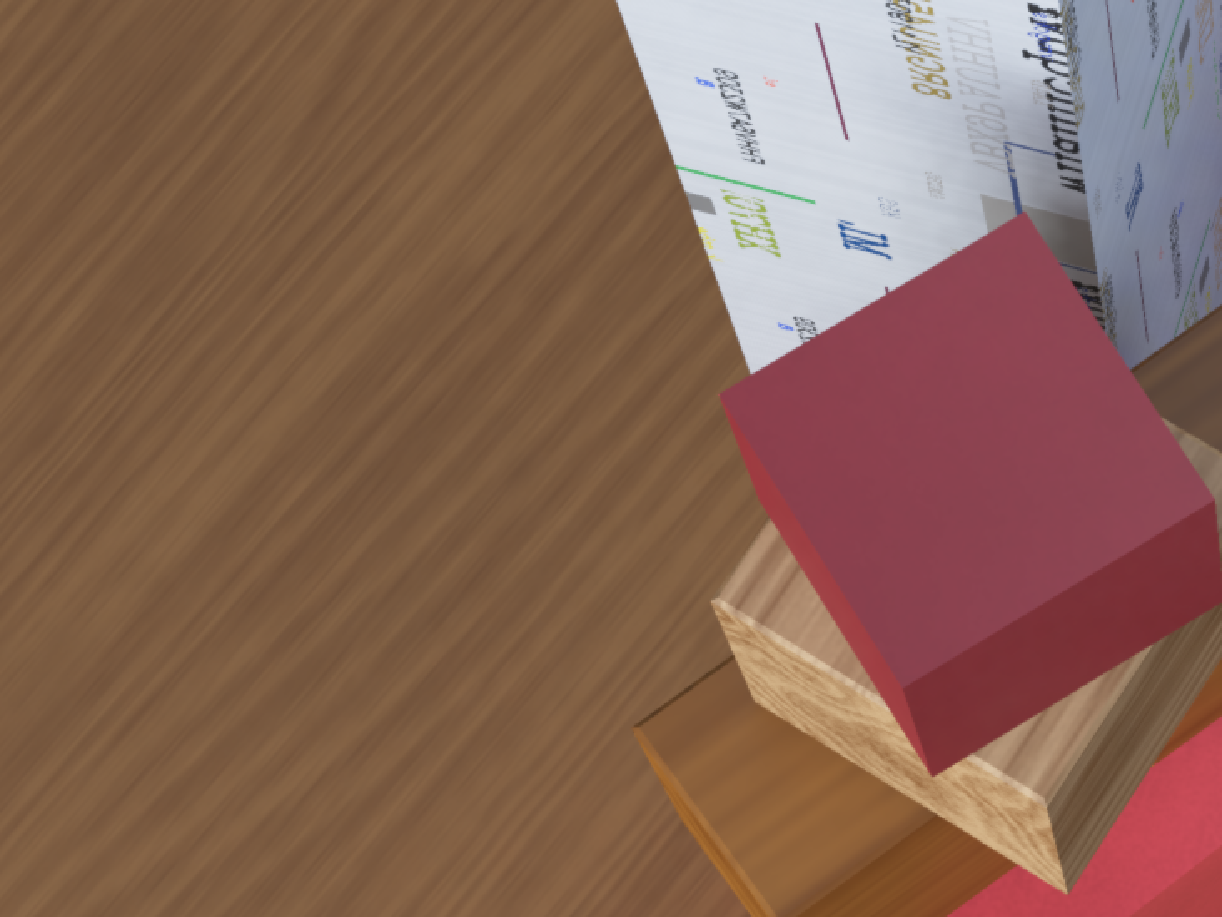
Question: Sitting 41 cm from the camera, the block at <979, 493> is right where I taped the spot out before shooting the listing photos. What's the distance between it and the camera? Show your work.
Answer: Depth = 41.0 cm (from the question)
Answer: 41.0 cm
